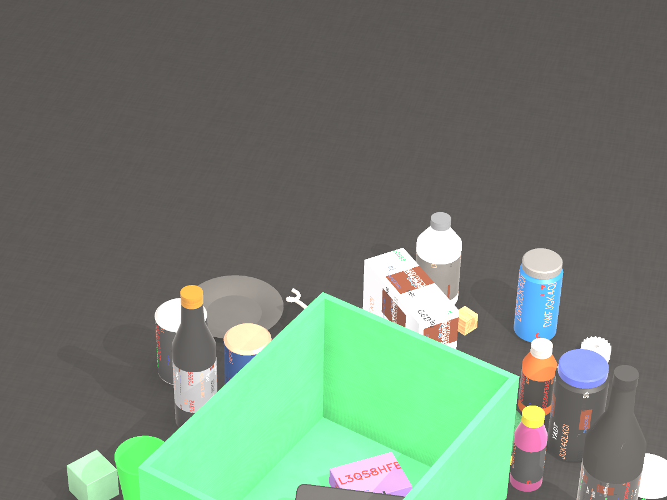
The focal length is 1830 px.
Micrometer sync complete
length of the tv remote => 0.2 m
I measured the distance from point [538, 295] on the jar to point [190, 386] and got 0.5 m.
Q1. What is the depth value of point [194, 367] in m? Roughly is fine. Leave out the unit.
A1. 2.3

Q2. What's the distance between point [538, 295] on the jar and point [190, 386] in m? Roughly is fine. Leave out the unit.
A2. 0.5

